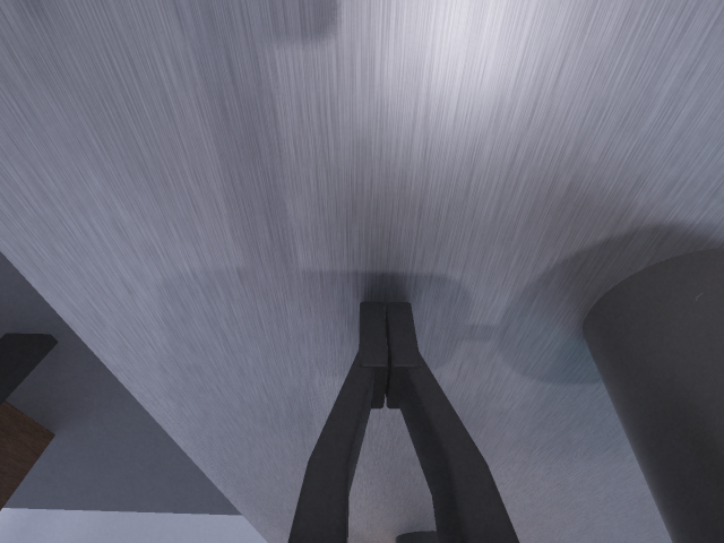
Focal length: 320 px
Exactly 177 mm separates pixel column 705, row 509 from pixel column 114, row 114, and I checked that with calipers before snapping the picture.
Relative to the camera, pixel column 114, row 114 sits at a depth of 84 mm.
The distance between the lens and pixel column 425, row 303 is 128 mm.
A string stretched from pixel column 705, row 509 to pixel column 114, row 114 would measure 177 mm.
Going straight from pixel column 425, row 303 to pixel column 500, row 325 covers 36 mm.
